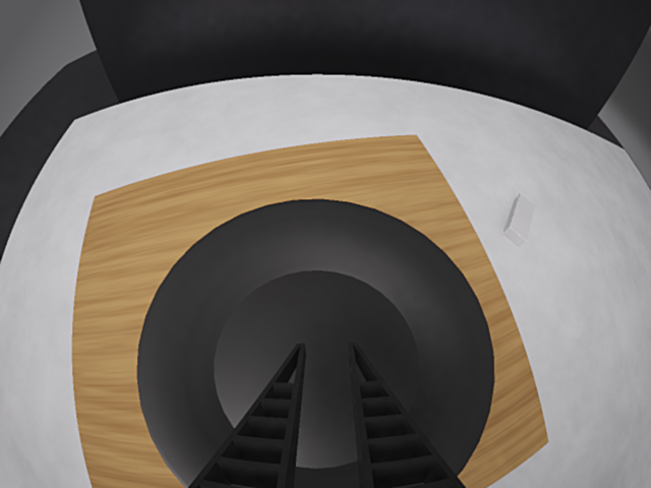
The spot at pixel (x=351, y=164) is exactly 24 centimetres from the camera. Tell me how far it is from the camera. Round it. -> 24 centimetres
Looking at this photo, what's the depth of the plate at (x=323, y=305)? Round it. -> Approximately 17 centimetres
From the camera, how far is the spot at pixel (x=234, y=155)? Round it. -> Approximately 24 centimetres
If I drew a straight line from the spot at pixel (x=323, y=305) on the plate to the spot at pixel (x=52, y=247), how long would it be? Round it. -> Approximately 29 centimetres
